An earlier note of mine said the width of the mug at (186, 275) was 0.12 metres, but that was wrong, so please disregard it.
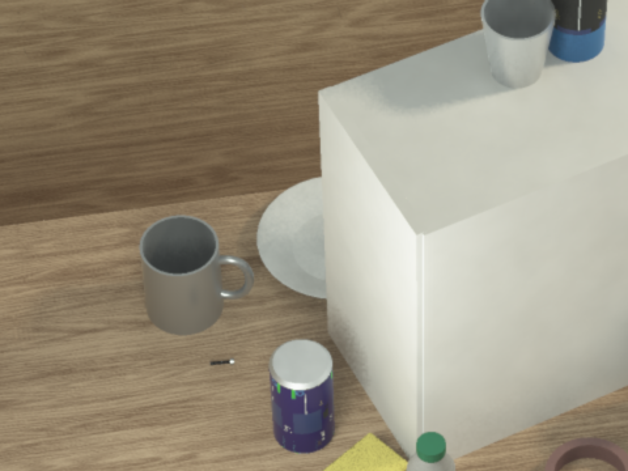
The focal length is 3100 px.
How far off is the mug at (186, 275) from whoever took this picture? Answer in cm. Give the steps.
True span ≈ 12.3 cm
Opposite edges: (143, 234), (220, 314)
Span in the image = √((220 - 143)² + (314 - 234)²) = 111 px
Depth = focal length · true span / span in the image = 3100 · 12.3 / 111 = 343.5 cm
